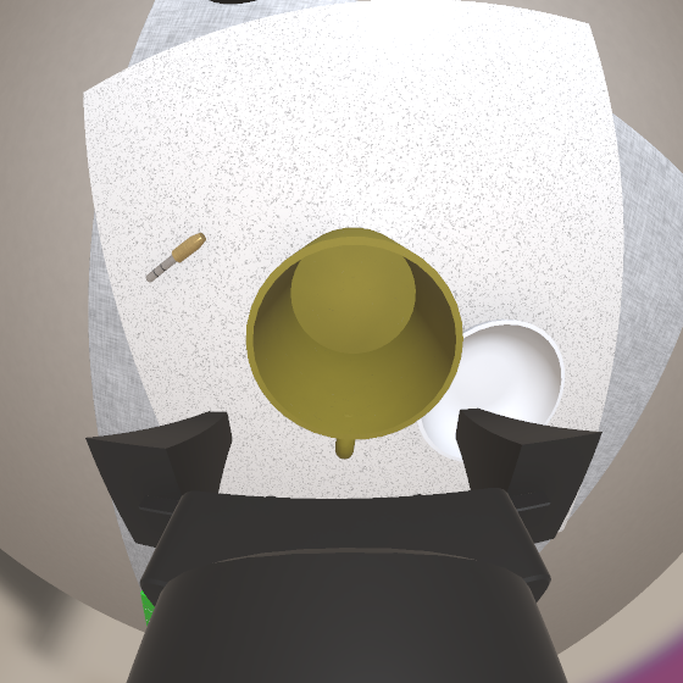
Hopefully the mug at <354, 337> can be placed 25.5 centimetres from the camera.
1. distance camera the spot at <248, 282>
22.1 centimetres.
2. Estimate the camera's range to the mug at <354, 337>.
22.9 centimetres.
